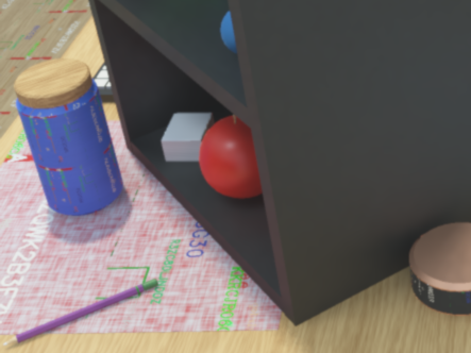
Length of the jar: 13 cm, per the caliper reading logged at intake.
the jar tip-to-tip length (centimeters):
13
